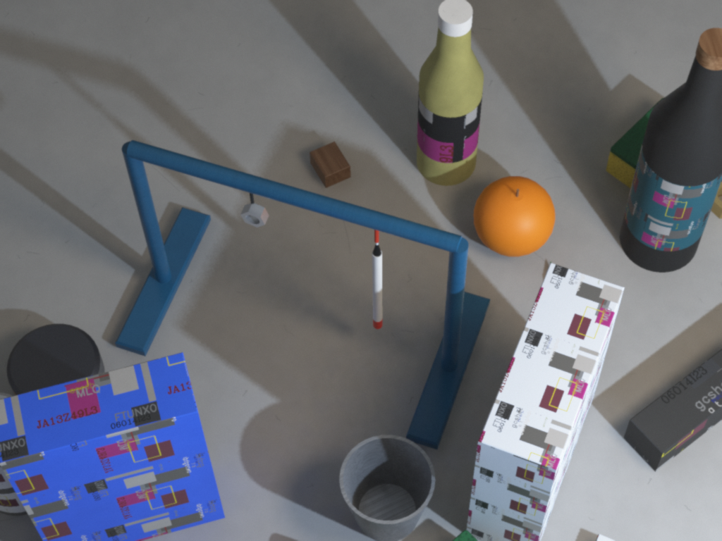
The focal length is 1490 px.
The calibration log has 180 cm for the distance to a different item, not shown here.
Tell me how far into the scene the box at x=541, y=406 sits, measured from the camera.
114.5 cm

